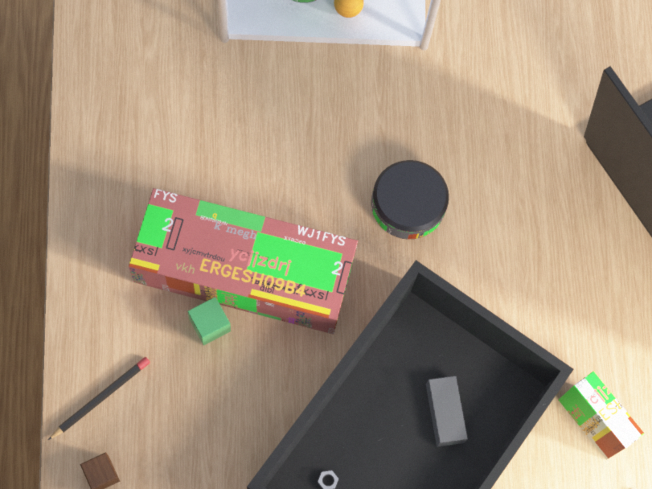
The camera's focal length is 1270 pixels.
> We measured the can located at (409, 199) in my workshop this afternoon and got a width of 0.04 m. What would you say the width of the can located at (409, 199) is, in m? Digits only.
0.04
